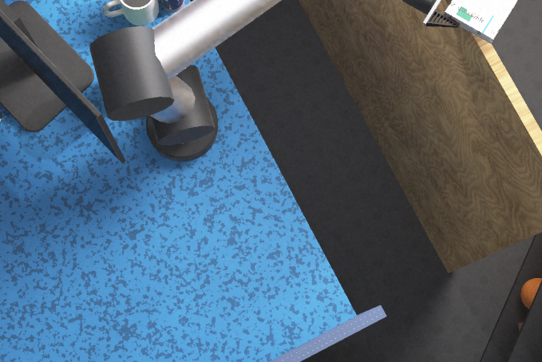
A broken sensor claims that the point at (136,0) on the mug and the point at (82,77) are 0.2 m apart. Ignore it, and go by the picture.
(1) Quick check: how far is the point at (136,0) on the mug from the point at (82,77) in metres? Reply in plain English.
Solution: It's about 0.18 m.
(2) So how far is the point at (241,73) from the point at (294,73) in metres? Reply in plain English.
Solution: The distance is about 0.14 m.
